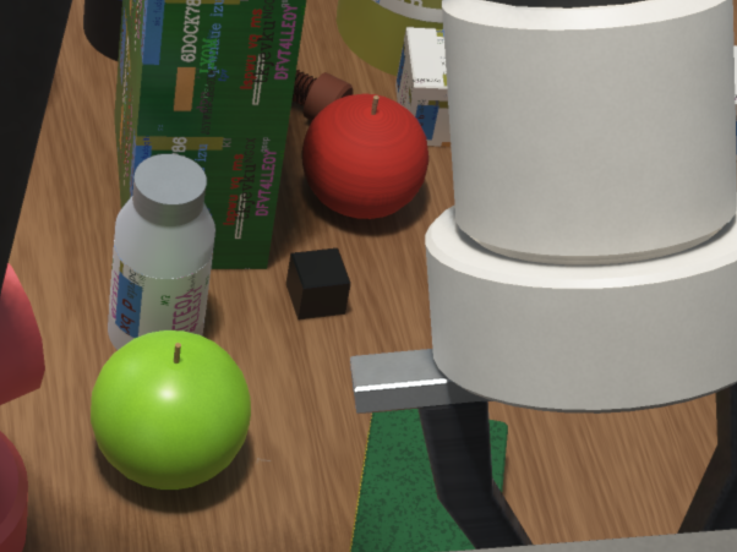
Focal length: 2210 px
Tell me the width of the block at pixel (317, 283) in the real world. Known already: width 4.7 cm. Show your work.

True size = 4.7 cm (as stated)
There's nothing to calculate: the width is 4.7 cm.
